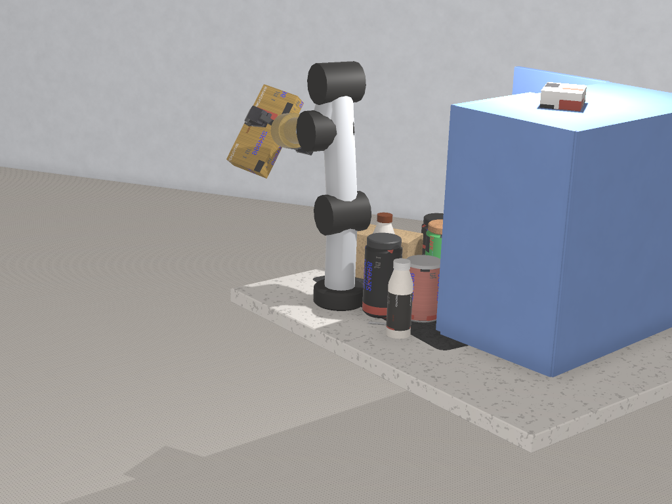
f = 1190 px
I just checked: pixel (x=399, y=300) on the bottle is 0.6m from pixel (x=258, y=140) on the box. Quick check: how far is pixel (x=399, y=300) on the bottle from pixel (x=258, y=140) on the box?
0.6m
